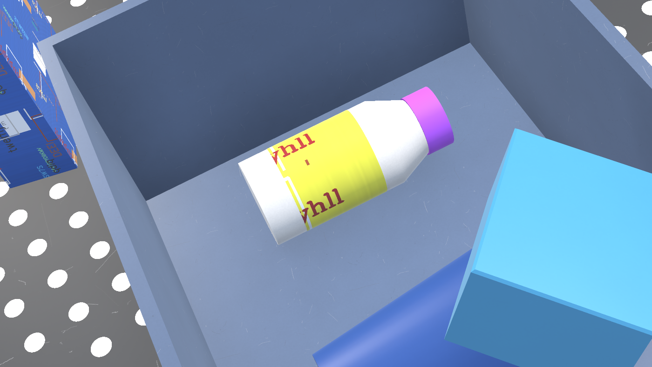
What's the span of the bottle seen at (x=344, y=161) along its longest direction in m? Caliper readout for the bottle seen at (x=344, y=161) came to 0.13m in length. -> 0.13m
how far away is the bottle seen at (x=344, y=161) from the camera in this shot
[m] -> 0.656m
